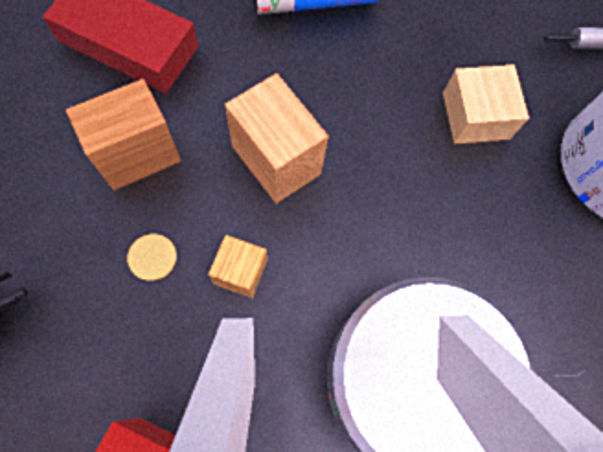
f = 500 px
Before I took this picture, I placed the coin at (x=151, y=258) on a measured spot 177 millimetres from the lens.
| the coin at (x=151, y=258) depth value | 177 millimetres |
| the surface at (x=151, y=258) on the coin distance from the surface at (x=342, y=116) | 91 millimetres |
